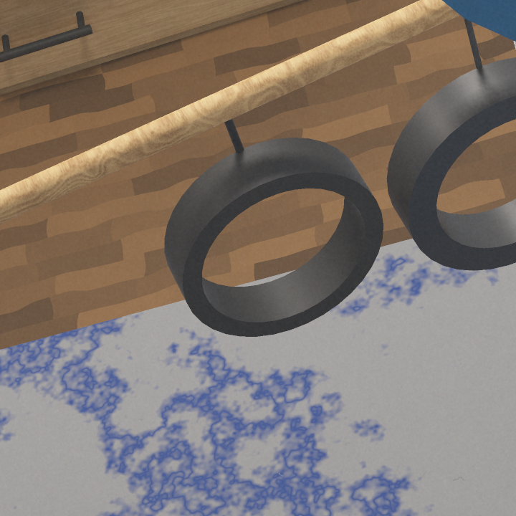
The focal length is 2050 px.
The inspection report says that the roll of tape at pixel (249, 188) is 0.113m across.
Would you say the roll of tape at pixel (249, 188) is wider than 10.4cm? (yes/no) yes
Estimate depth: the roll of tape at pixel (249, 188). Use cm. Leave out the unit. 105.7
